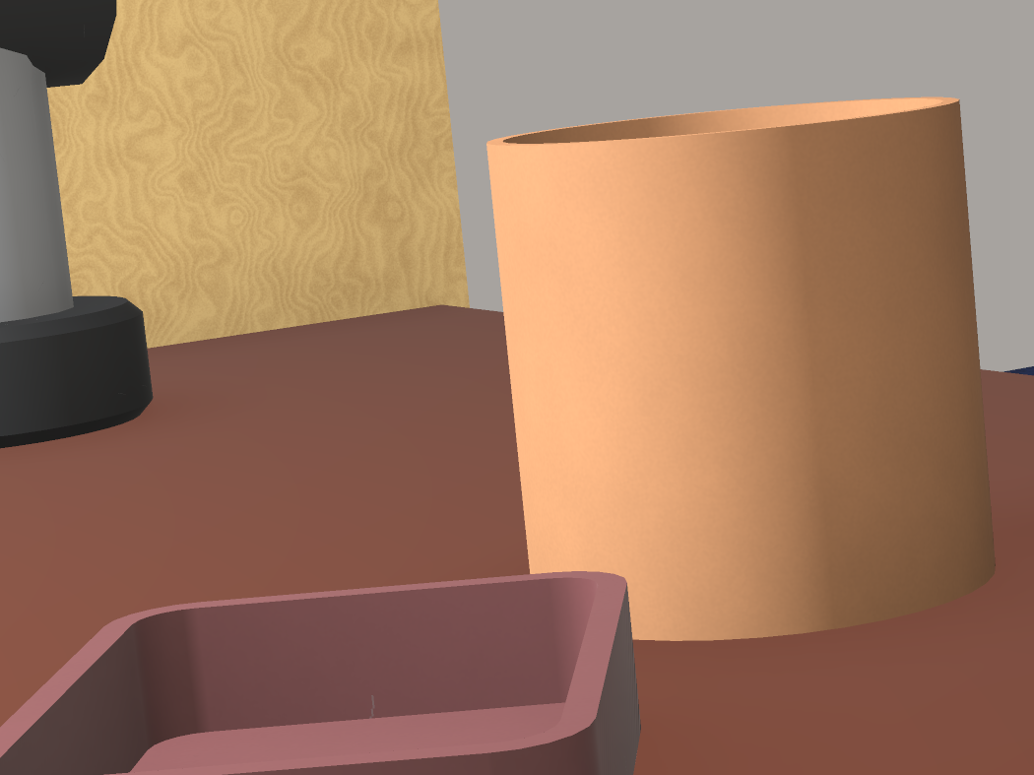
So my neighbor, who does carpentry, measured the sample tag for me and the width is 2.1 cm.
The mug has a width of 8.6 cm.
